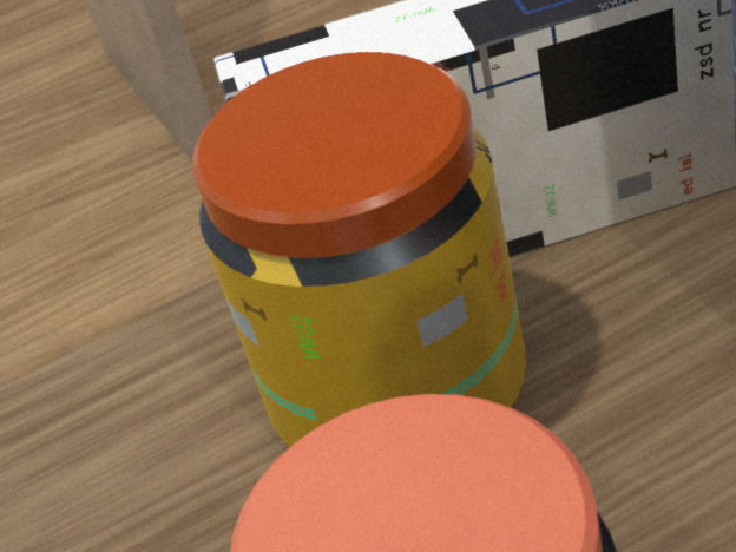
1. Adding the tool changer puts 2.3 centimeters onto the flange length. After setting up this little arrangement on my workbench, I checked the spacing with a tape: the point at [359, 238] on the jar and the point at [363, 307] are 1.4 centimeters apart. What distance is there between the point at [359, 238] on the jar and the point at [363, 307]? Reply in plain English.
Straight line: 1.4 centimeters.
